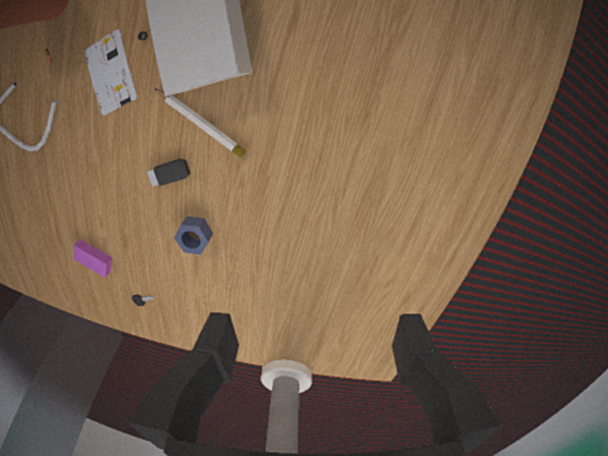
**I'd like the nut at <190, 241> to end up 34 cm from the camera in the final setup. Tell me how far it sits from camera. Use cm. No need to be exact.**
~35 cm

